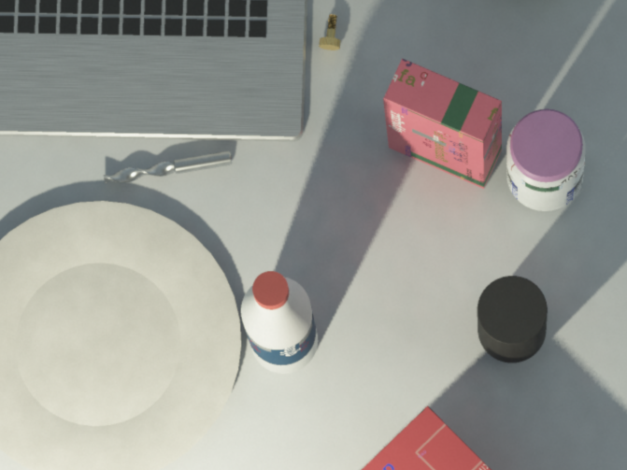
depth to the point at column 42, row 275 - 12 feet
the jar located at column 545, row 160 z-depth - 12 feet
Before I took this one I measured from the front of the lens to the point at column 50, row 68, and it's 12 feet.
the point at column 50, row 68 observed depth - 12 feet
